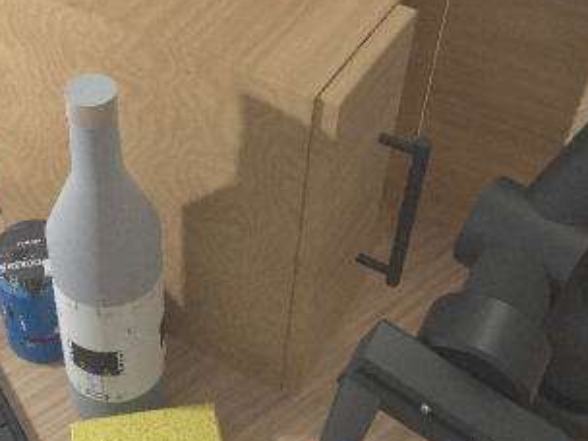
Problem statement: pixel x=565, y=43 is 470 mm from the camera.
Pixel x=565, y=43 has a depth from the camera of 470 mm.
